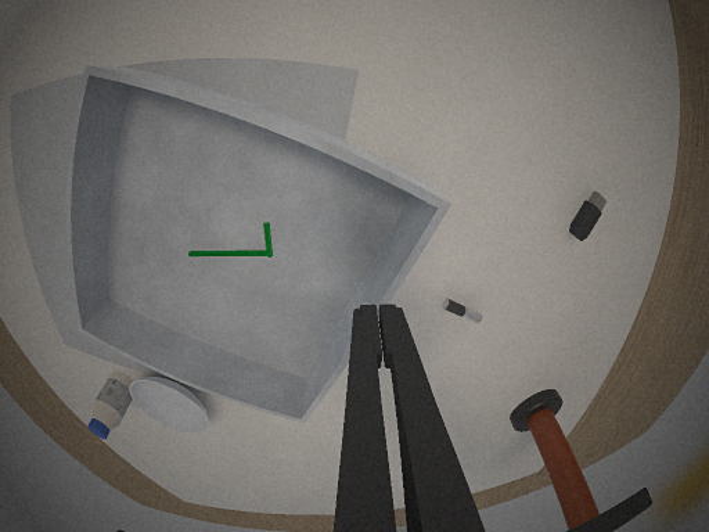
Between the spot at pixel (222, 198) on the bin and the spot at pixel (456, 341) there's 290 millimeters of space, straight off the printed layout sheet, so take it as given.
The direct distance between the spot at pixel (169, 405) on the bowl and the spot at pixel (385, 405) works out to 339 millimeters.
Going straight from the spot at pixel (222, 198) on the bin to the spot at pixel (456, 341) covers 290 millimeters.
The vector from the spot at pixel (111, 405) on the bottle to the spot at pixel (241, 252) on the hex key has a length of 335 millimeters.
